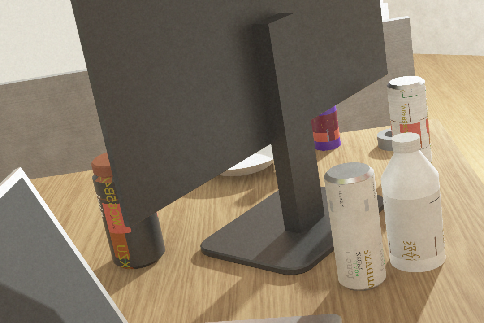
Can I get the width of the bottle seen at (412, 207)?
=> 2.4 in
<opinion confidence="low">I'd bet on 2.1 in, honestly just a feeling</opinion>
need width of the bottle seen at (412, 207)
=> 2.4 in
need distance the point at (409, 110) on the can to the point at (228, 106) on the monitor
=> 12.6 in
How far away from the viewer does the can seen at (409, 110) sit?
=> 42.6 in
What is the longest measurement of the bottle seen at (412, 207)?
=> 6.2 in
